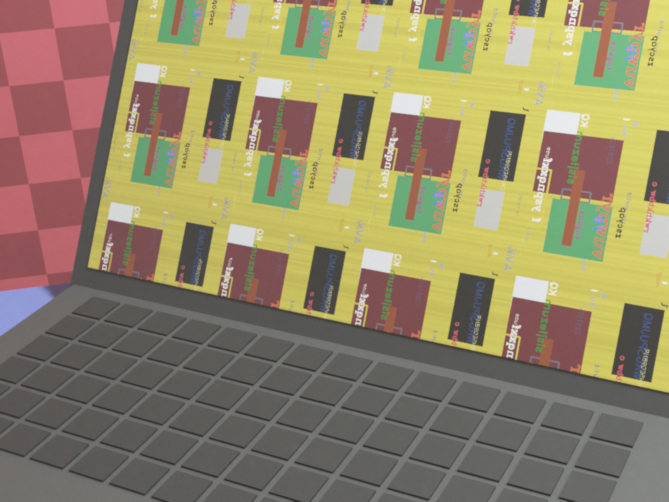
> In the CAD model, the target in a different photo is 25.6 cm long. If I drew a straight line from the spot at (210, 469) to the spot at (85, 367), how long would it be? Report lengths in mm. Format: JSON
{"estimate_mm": 98}
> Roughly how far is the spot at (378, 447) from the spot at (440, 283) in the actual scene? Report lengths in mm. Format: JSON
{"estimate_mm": 83}
